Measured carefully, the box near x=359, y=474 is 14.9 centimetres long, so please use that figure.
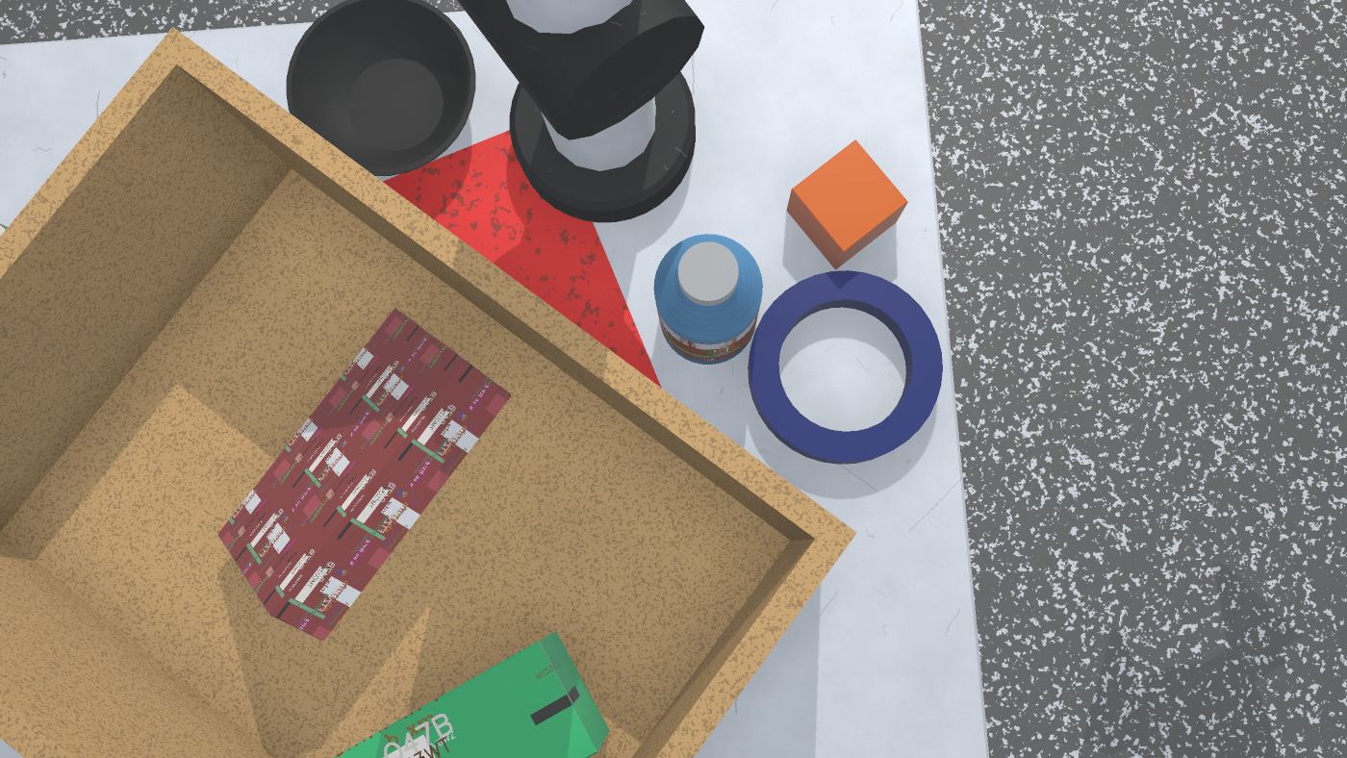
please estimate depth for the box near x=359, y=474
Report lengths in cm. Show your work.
True size ≈ 14.9 cm (your figure)
Opposite edges: (261, 600), (452, 350)
Size in the image = √((452 - 261)² + (600 - 350)²) = 315 px
Focal length ≈ 1260 px
Distance = focal length · true size / size in the image = 1260 · 14.9 / 315 = 59.6 cm
